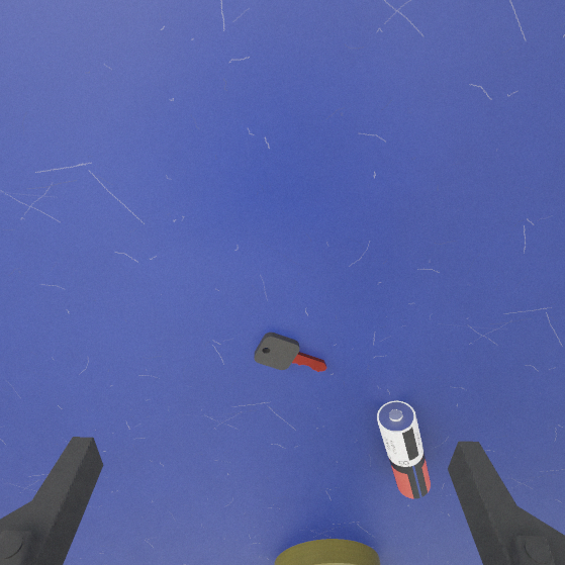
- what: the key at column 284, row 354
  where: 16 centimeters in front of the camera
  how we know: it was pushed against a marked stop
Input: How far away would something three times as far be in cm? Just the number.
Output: 48
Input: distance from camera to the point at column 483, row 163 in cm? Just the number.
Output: 12.2
